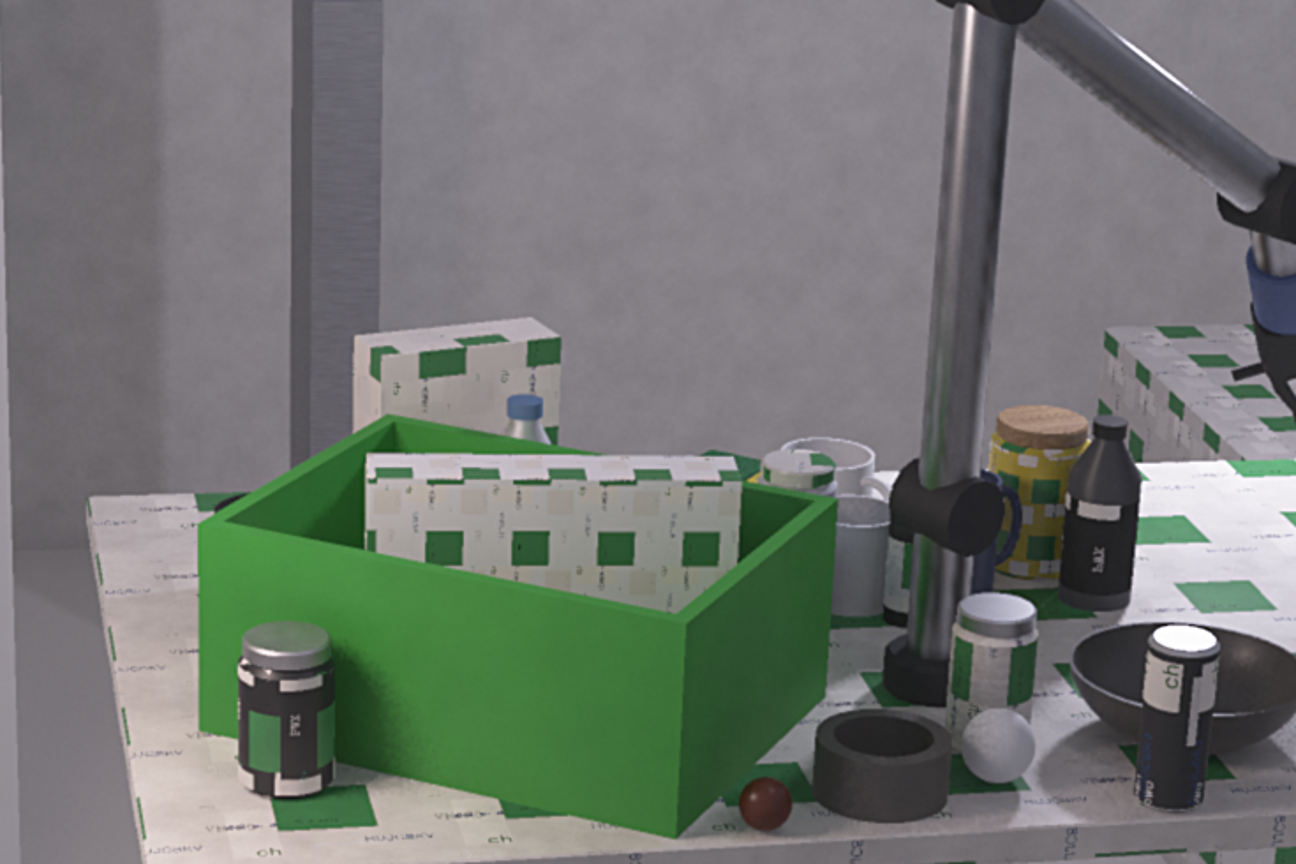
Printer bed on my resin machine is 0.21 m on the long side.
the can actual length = 0.14 m.
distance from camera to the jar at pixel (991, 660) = 2.65 m.
